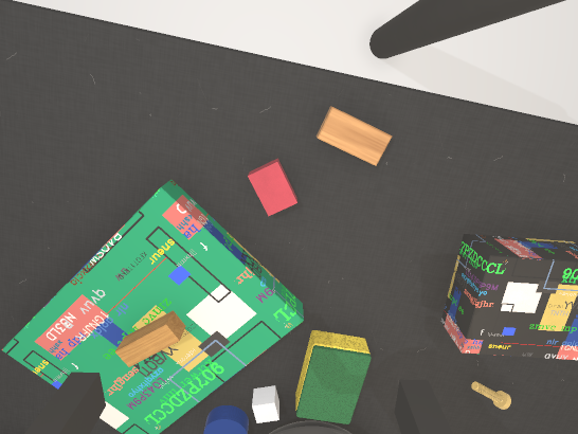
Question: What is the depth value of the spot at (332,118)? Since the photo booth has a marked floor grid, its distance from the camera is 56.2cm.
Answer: 56.2cm from the camera.

